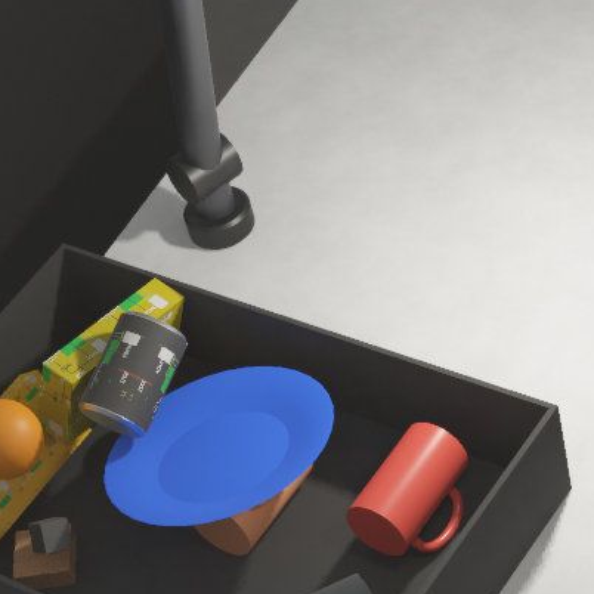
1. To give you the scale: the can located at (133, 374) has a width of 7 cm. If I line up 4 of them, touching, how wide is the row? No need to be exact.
28 cm
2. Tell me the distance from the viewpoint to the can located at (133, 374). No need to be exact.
204 cm
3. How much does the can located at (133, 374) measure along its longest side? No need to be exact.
12 cm
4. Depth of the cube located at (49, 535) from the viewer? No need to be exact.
205 cm
